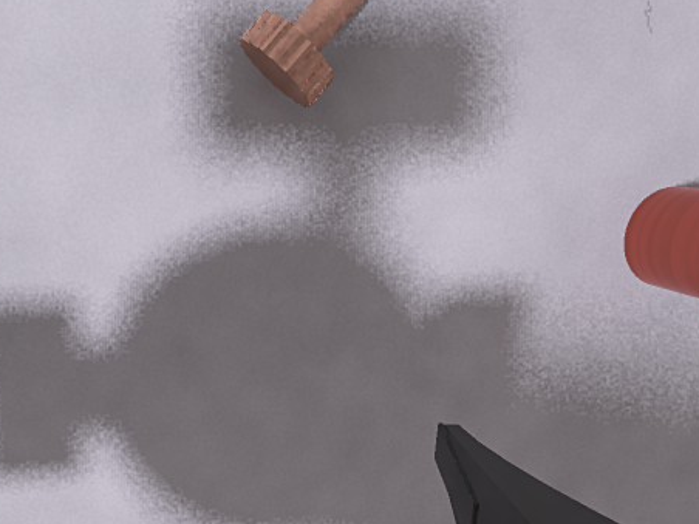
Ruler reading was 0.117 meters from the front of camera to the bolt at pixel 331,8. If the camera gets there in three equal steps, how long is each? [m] 0.039 meters.
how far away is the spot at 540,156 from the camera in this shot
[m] Approx. 0.148 meters.
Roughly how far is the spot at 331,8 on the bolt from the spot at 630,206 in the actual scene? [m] Approx. 0.088 meters.
